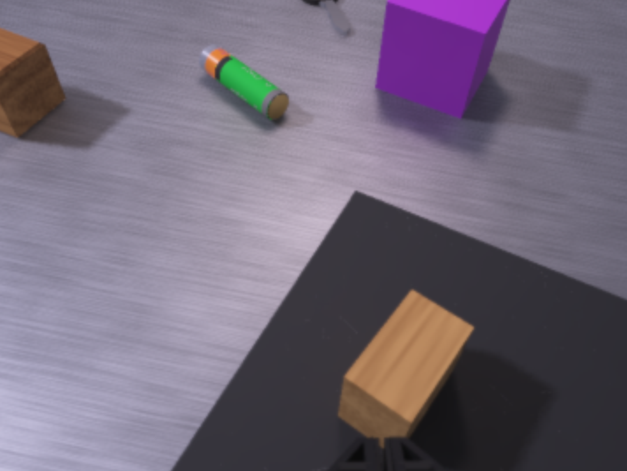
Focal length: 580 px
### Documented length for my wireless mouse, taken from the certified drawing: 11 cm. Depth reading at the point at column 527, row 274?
20.1 cm

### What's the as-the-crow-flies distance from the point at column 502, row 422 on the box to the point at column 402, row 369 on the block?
4.4 cm

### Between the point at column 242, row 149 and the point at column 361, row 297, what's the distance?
10.5 cm

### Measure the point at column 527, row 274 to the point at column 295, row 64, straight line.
17.1 cm

